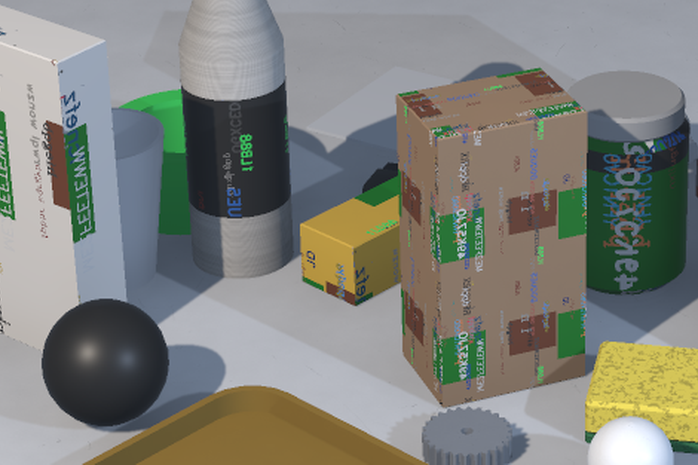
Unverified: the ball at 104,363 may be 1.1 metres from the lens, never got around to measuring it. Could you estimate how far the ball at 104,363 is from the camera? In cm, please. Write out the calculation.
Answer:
Real span ≈ 6.5 cm
Edge pixels: (42, 362), (168, 362)
Span in pixels = 168 - 42 = 126 px
Focal length ≈ 2550 px
Distance from the camera = focal length * real span / span in pixels = 2550 * 6.5 / 126 = 131.5 cm
